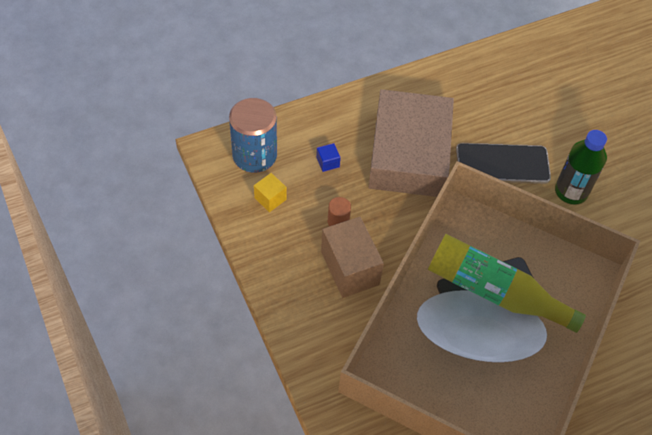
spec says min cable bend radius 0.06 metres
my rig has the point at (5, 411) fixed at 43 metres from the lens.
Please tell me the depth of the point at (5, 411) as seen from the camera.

43 metres can't be right. It looks like about 2.22 metres.

